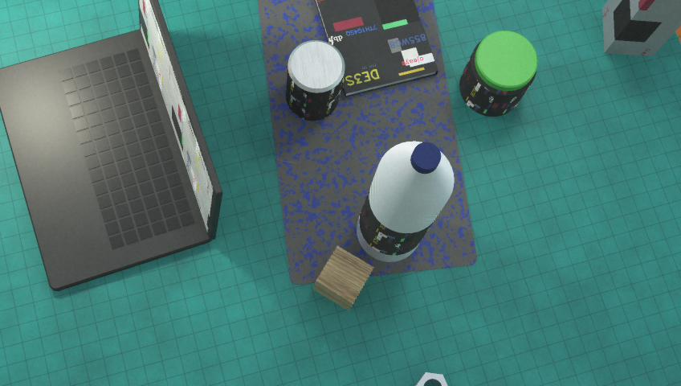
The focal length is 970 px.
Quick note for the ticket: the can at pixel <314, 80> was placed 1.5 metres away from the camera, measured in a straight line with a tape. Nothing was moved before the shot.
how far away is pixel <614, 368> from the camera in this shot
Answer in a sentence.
Along the camera's viewing axis, pixel <614, 368> is 1.54 metres out.
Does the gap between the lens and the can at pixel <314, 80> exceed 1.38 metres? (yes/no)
Yes.
